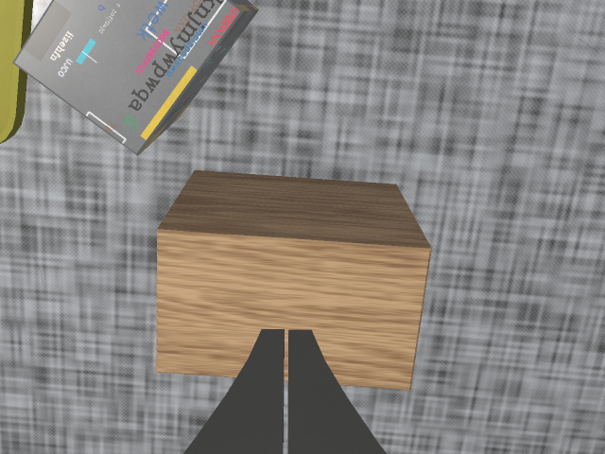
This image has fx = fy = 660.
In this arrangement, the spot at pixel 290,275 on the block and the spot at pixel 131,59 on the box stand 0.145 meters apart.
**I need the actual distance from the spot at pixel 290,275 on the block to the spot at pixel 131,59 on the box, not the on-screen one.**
0.145 meters

